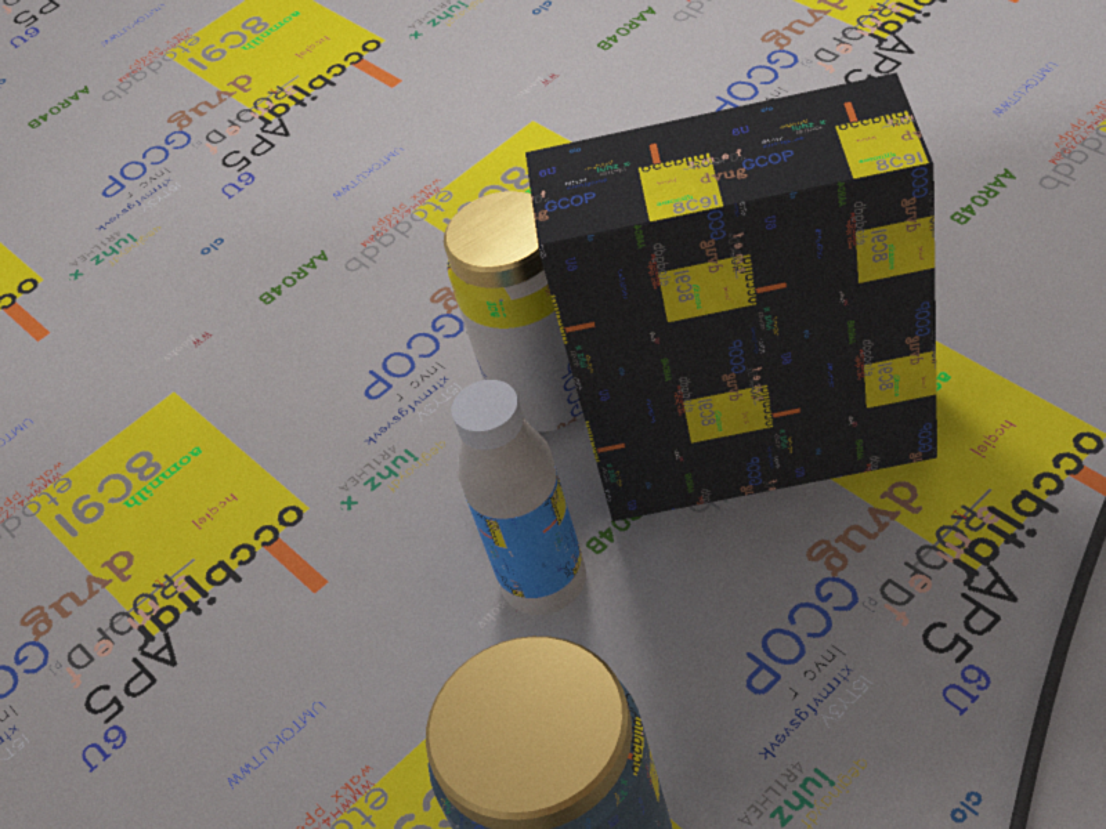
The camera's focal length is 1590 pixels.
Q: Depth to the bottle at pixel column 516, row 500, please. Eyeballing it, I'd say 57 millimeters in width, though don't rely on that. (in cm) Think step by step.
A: True size ≈ 4.4 cm
Edge pixels: (471, 513), (559, 480)
Size in the image = √((559 − 471)² + (513 − 480)²) = 94 px
Distance from the camera = focal length × true size / size in the image = 1590 × 4.4 / 94 = 74.4 cm
